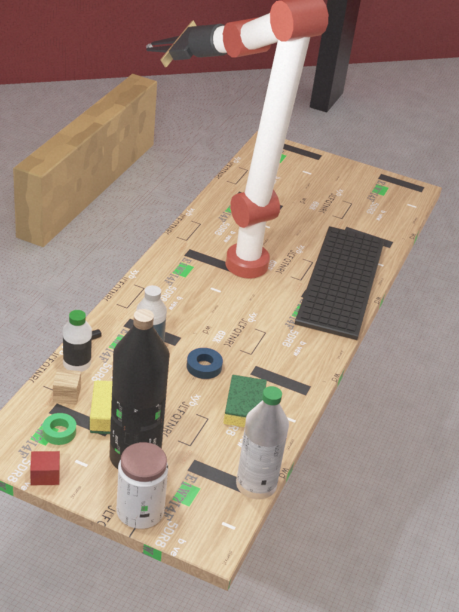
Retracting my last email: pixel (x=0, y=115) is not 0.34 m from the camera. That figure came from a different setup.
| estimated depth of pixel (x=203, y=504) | 1.63 m |
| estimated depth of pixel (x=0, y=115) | 3.78 m |
